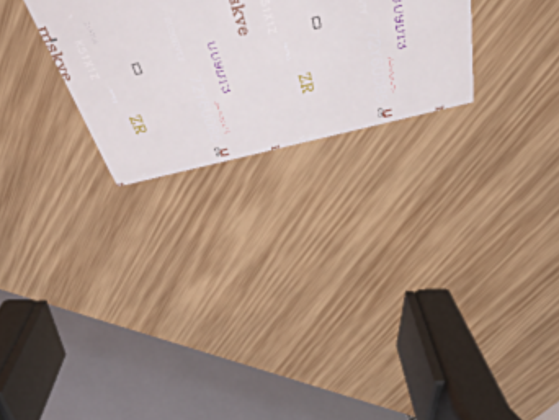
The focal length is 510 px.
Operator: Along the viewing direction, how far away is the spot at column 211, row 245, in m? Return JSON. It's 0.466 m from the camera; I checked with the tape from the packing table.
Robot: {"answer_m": 0.466}
